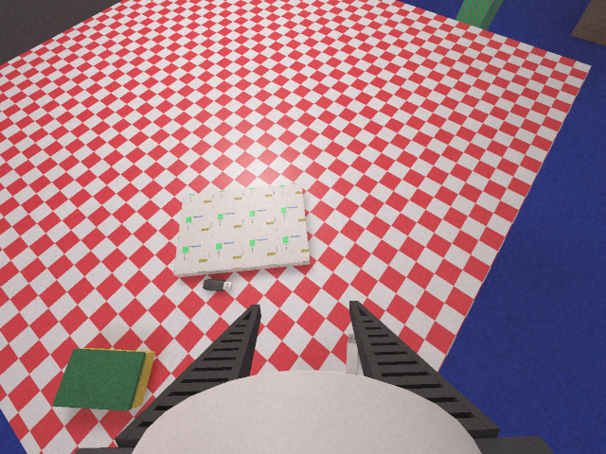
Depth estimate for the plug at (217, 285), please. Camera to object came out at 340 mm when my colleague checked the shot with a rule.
That's given as 340 mm.
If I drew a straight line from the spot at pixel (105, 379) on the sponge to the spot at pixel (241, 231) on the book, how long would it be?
230 mm
